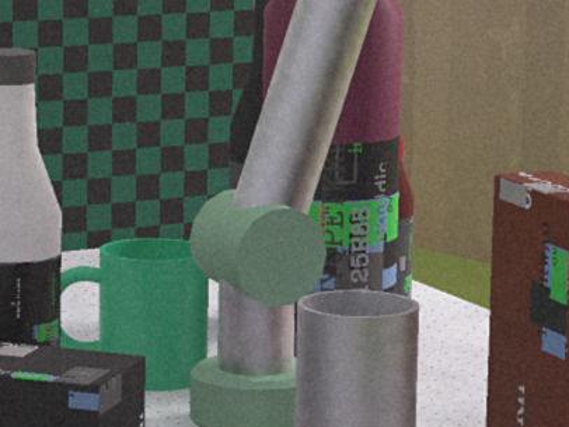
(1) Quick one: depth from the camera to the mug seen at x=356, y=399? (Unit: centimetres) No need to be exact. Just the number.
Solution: 161
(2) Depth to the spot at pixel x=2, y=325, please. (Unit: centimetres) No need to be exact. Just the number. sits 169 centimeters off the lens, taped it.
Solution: 169
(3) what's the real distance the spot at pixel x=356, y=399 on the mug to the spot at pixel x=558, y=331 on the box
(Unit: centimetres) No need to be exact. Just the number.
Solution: 12
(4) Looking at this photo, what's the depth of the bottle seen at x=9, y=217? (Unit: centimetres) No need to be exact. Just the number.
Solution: 168
